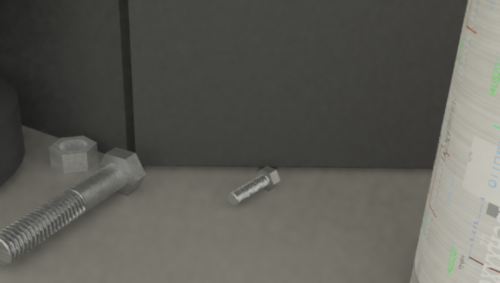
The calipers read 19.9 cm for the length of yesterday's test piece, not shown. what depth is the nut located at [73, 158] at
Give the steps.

Real size ≈ 2.2 cm
Opposite edges: (50, 157), (97, 152)
Size in pixels = √((97 − 50)² + (157 − 152)²) = 47 px
Focal length ≈ 570 px
Depth = focal length × real size / size in pixels = 570 × 2.2 / 47 = 26.7 cm
